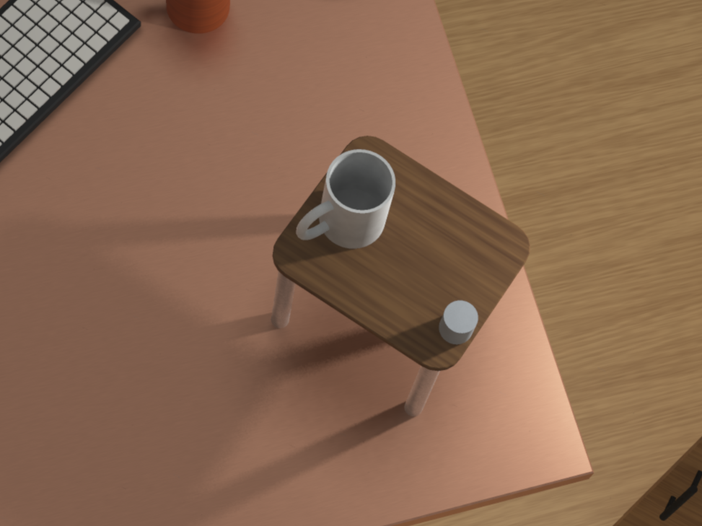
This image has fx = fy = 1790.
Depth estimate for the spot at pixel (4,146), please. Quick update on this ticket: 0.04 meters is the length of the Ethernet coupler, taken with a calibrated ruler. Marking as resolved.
1.98 meters.
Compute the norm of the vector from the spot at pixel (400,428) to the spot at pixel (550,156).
1.23 meters.
